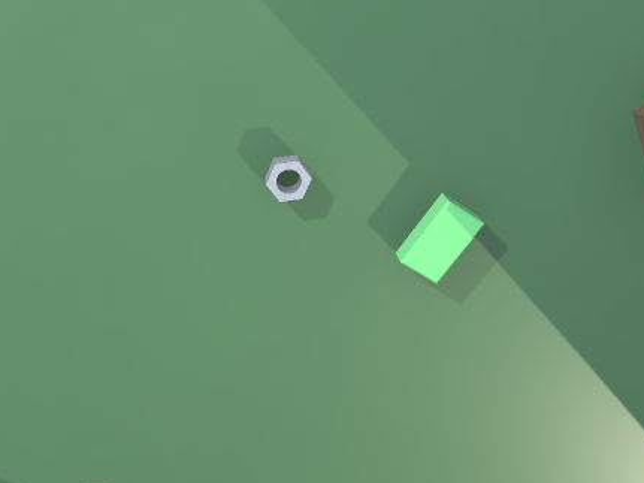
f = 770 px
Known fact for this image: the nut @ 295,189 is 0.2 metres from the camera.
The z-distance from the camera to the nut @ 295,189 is 0.2 metres.
